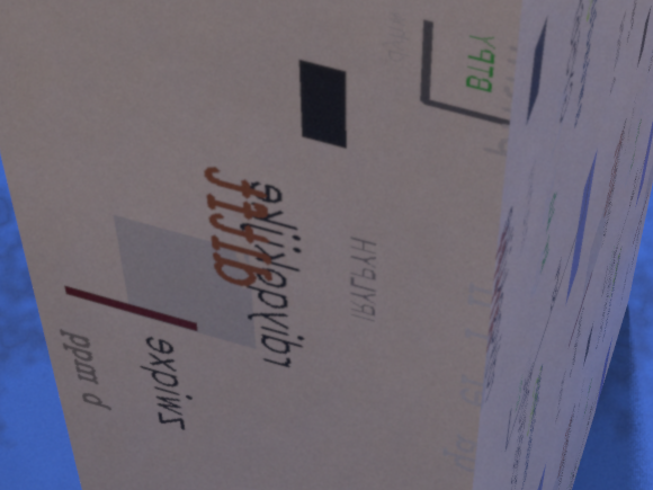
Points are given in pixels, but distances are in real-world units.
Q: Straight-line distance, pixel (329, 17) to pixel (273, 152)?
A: Around 21 mm.
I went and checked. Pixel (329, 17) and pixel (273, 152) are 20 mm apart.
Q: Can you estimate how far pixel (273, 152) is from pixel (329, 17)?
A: 20 mm.
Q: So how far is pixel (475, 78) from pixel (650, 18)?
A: Around 132 mm.
